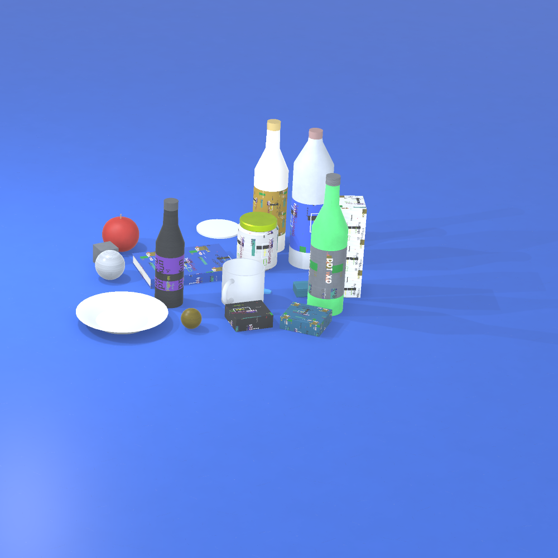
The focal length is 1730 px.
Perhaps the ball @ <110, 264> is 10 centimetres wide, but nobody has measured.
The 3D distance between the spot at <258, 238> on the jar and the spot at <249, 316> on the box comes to 28 centimetres.
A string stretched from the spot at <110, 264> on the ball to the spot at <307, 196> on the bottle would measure 45 centimetres.
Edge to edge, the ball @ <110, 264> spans 6 centimetres.
